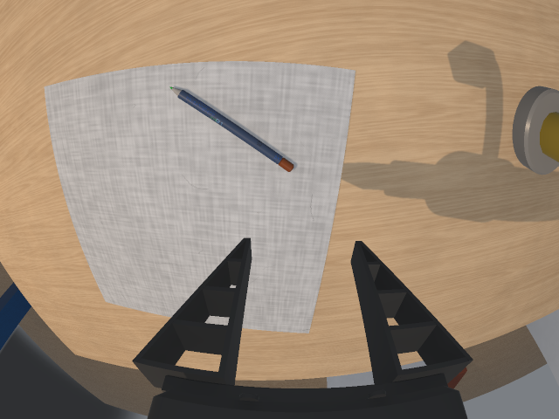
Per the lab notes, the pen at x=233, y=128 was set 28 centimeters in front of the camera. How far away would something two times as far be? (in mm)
560 millimetres.
